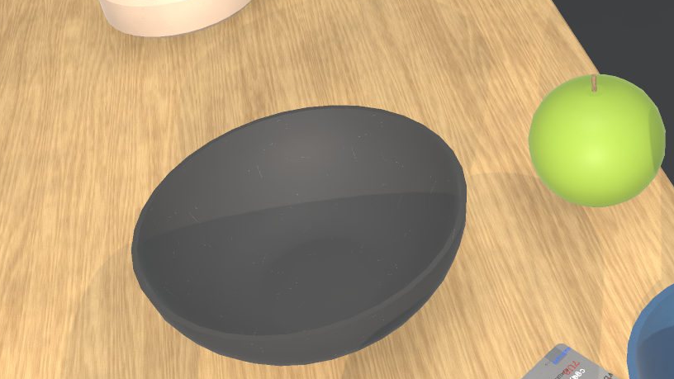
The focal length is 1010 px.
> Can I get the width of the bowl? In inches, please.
approx. 6.6 in
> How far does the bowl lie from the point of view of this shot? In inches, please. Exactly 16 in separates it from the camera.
16 in
